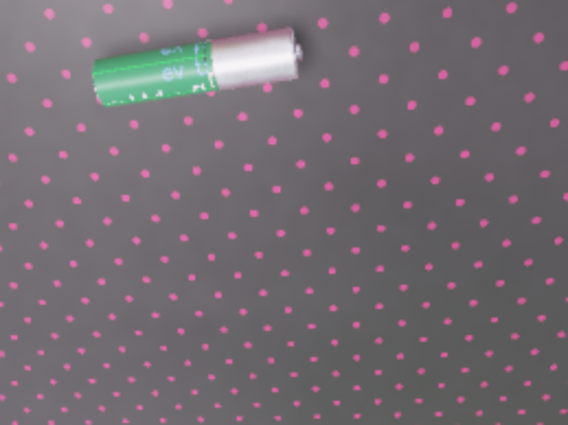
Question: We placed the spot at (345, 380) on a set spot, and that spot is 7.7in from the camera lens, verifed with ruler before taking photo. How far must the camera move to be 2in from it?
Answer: 5.7in

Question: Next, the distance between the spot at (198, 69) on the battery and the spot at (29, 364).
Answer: 4.6in

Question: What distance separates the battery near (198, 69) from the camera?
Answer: 5.4in

